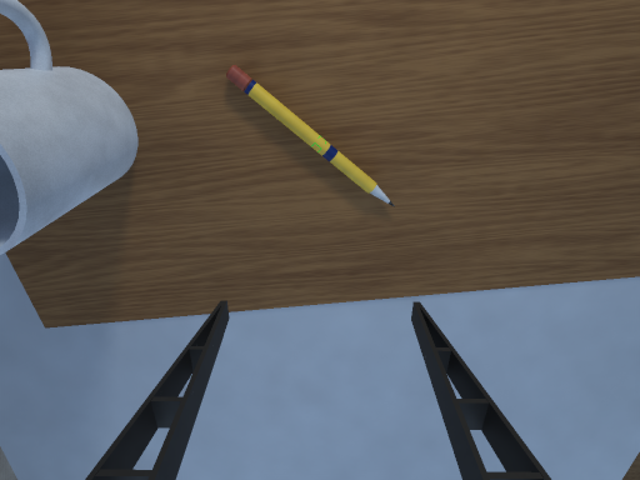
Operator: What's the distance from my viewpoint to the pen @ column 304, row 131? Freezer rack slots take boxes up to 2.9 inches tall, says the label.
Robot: Around 10 inches.
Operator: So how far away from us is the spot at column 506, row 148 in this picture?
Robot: Around 10.6 inches.
